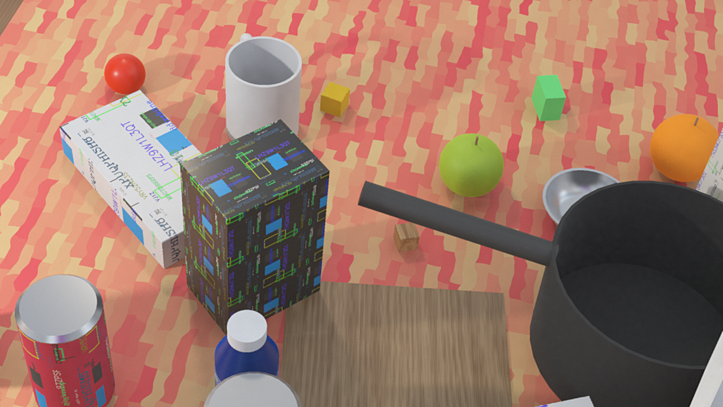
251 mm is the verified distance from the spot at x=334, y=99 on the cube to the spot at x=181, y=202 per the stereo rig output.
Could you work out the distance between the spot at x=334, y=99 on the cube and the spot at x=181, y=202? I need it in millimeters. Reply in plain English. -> Straight line: 251 mm.
